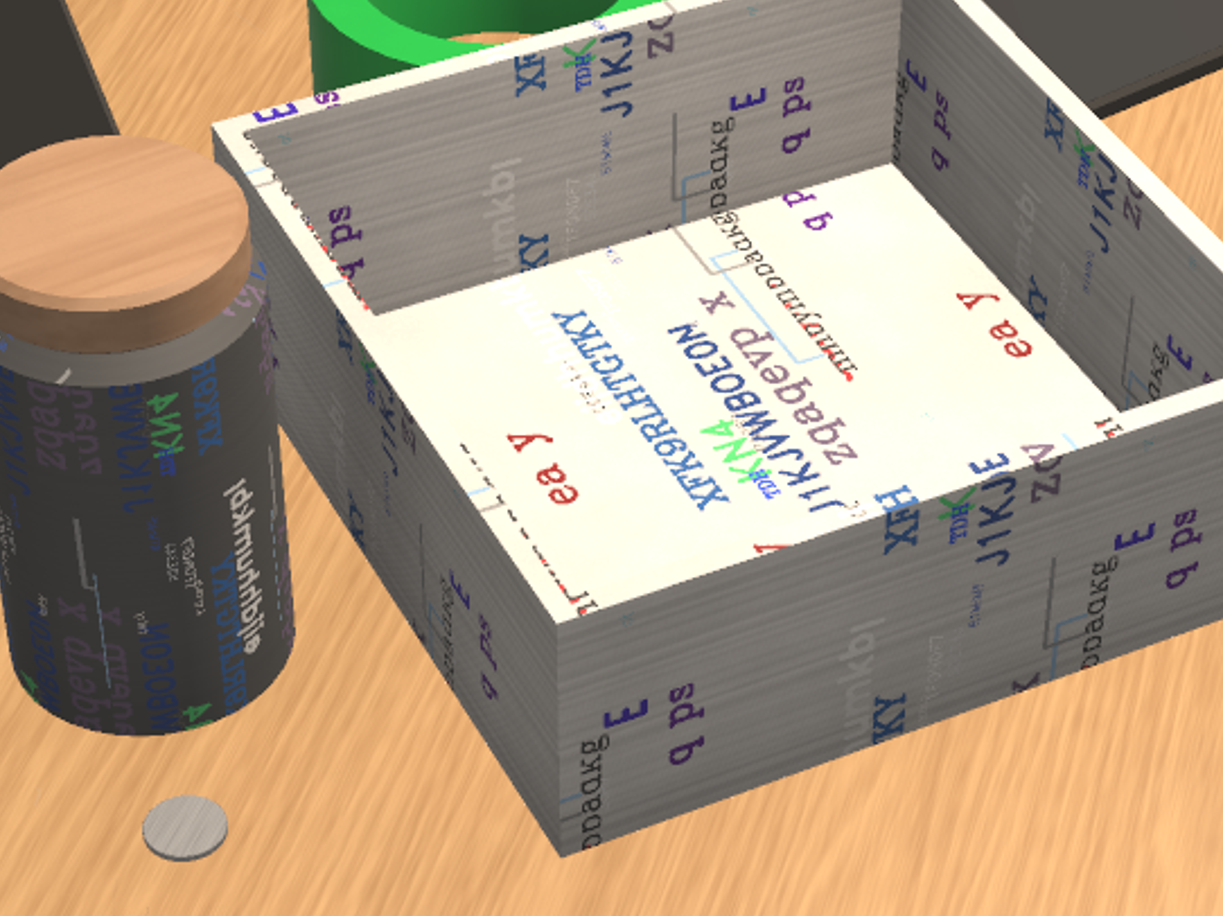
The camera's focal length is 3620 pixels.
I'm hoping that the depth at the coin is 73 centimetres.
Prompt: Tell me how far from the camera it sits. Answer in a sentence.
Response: The coin is at a depth of 81.1 centimetres.

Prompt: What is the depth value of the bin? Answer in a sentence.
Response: Relative to the camera, the bin sits at a depth of 93.7 centimetres.

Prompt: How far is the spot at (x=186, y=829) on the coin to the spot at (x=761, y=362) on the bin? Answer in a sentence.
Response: From the spot at (x=186, y=829) on the coin to the spot at (x=761, y=362) on the bin it is 21.1 centimetres.

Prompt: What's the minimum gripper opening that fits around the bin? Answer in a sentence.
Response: Width-wise, the bin comes in at 21.8 centimetres.

